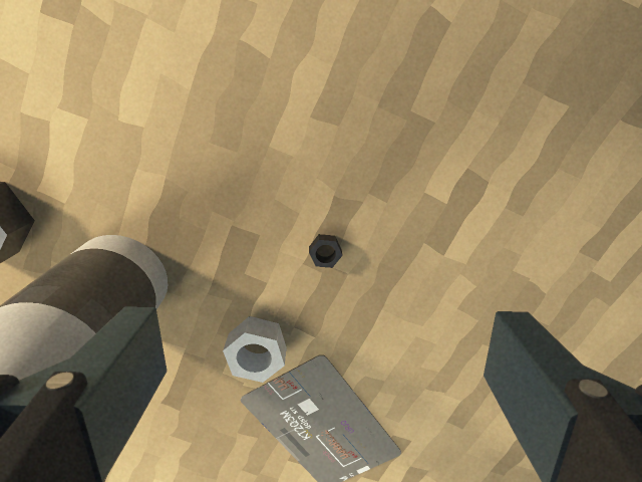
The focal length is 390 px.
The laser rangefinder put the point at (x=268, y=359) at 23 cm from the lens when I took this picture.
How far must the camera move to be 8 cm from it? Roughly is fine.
Going by the figure you gave, it's 15 cm.
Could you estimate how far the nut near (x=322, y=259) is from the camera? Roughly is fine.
The camera is 21 cm from the nut near (x=322, y=259).
